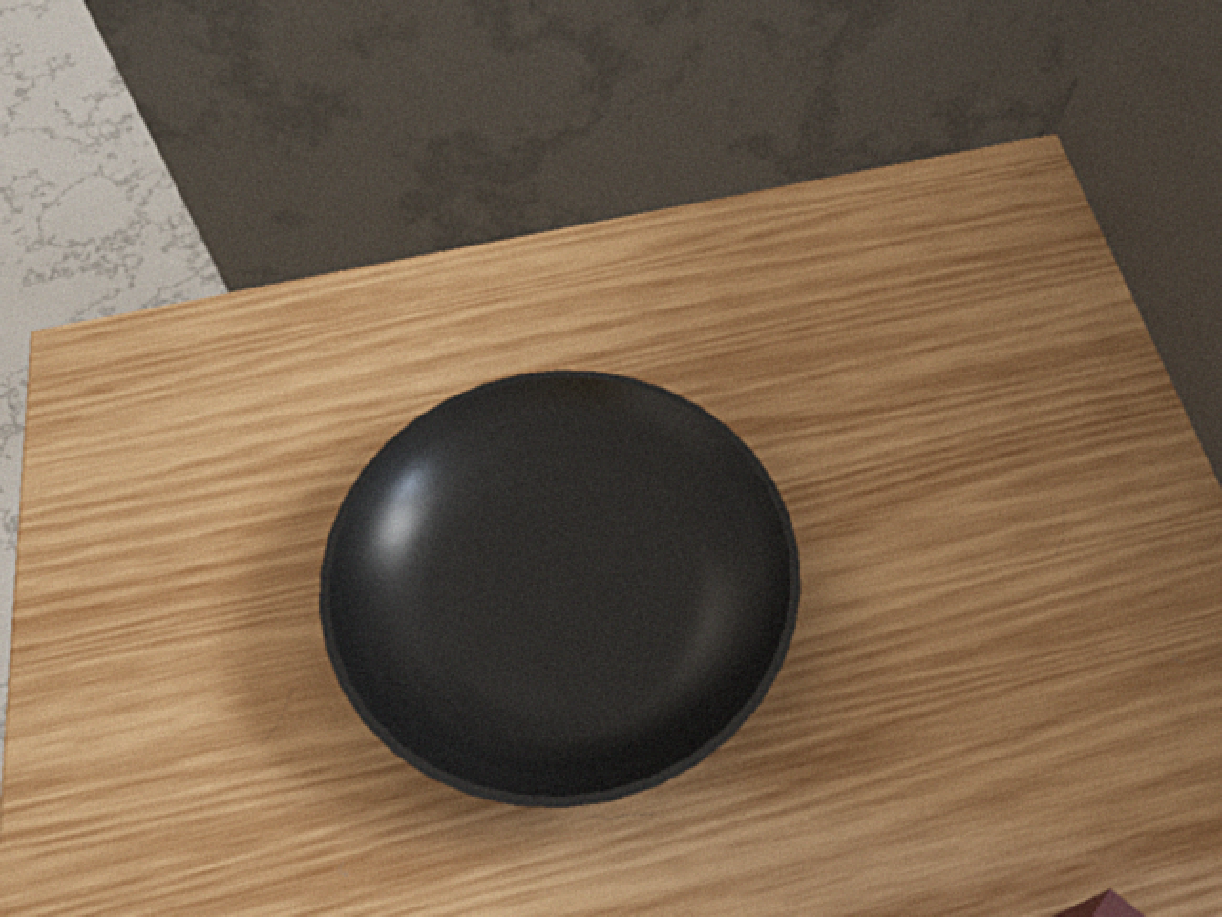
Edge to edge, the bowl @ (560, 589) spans 142 mm.
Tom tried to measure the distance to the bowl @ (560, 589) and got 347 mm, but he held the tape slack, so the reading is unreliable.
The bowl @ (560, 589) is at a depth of 333 mm.
